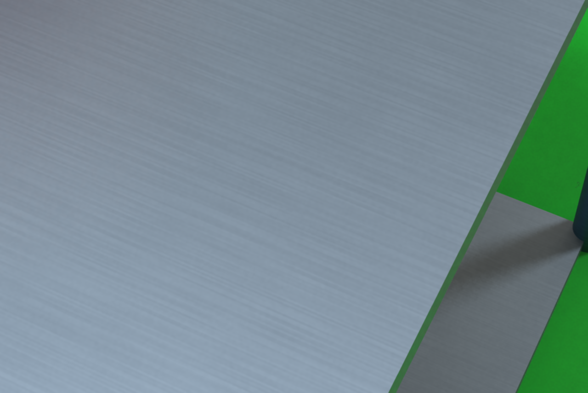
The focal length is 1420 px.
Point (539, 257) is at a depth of 51.8 centimetres.
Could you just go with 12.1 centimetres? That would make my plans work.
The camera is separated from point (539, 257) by 51.8 centimetres.
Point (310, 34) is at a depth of 27.4 centimetres.
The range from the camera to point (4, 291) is 24.6 centimetres.
